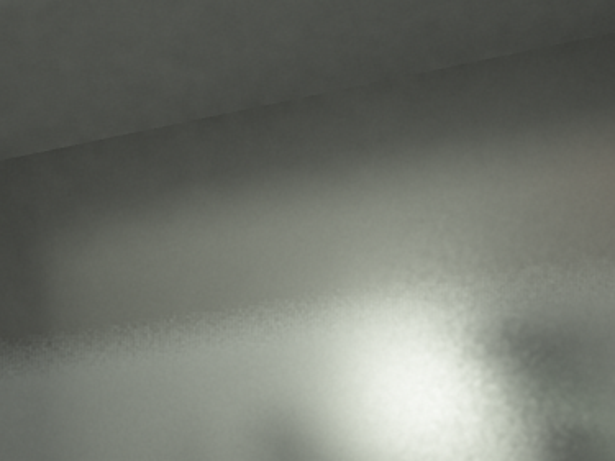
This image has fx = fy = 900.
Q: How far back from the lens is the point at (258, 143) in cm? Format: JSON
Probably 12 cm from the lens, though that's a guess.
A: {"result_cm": 14.7}
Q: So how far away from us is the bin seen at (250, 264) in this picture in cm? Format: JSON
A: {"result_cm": 14.5}
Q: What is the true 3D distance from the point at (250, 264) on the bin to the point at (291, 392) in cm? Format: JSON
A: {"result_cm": 2.2}
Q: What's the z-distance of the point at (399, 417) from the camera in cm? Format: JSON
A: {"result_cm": 13.6}
